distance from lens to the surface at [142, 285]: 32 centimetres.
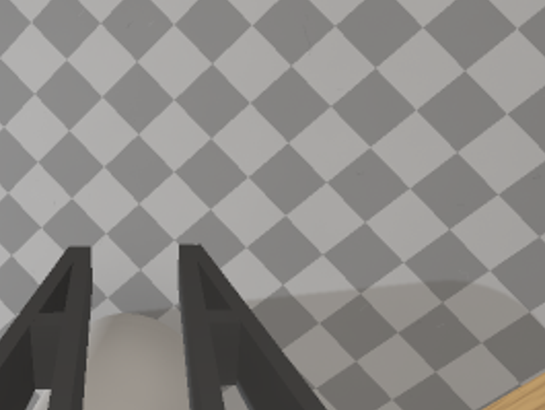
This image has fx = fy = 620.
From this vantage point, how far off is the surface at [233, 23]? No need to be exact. 27 centimetres
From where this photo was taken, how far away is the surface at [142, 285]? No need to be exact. 32 centimetres
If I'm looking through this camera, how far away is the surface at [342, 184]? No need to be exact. 29 centimetres
